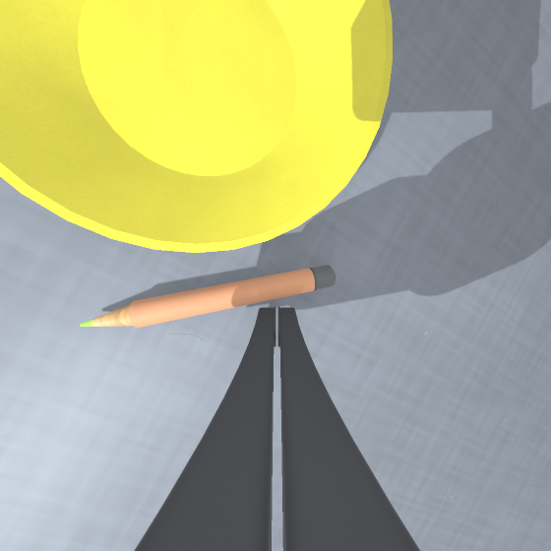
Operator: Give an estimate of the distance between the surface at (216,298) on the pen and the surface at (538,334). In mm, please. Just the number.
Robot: 209
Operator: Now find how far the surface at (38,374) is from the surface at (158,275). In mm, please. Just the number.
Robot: 61
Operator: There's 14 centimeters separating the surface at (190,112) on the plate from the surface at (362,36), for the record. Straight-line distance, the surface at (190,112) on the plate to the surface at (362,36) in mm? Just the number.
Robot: 140
